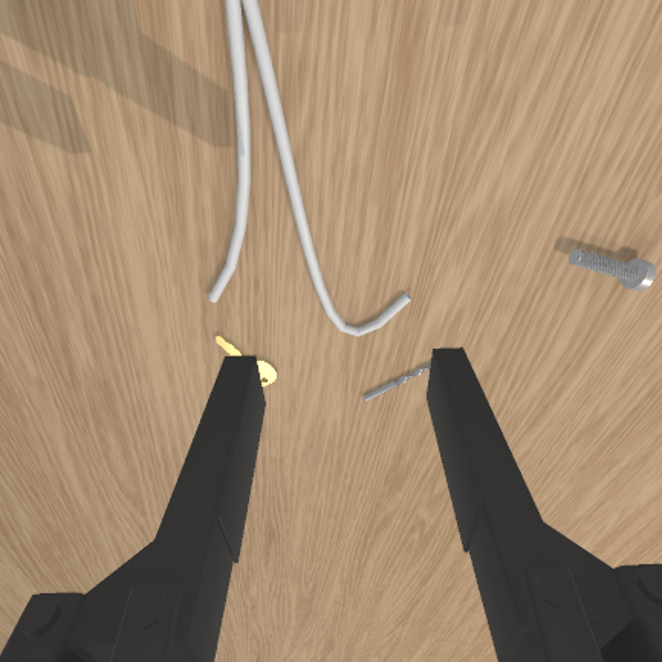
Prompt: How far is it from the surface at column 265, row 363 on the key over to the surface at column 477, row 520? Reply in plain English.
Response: Straight-line distance, the surface at column 265, row 363 on the key to the surface at column 477, row 520: 17.2 cm.

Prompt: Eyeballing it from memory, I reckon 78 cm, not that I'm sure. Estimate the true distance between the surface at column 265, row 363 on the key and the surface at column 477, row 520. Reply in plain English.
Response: The 3D distance between the surface at column 265, row 363 on the key and the surface at column 477, row 520 comes to 17.2 cm.

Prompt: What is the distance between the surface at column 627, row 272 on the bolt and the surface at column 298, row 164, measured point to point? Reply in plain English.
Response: The vector from the surface at column 627, row 272 on the bolt to the surface at column 298, row 164 has a length of 16.5 cm.

